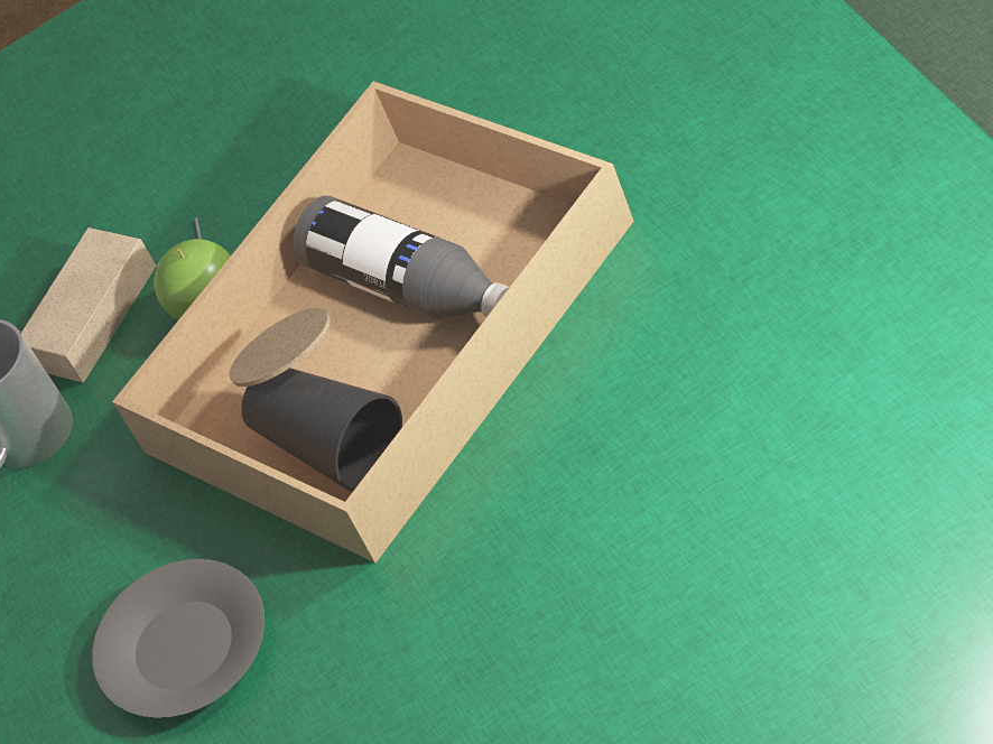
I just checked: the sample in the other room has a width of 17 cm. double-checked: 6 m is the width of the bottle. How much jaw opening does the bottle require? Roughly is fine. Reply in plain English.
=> It looks closer to 6 cm, so I'd double-check that 6 m.
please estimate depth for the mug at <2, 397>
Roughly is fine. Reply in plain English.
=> It's about 232 cm away.
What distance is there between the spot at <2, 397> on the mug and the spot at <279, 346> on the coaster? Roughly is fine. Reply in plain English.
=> Roughly 24 cm in a straight line.
